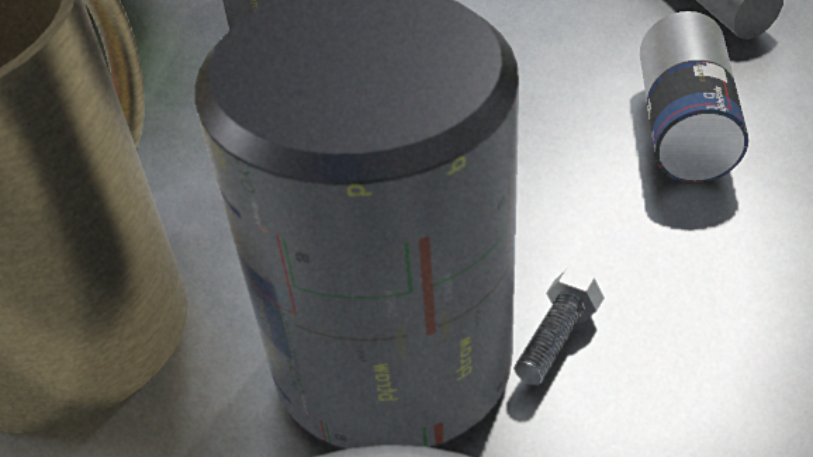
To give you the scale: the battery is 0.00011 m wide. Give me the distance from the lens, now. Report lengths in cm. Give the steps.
0.00011 m can't be right, so I'll go by the picture.
Physical size ~ 3.1 cm
Edges: (649, 108), (735, 86)
Size in pixels = sqrt((735 - 649)**2 + (108 - 86)**2) = 89 px
Focal length ~ 990 px
Distance from the camera = focal length * physical size / size in pixels = 990 * 3.1 / 89 = 34.5 cm
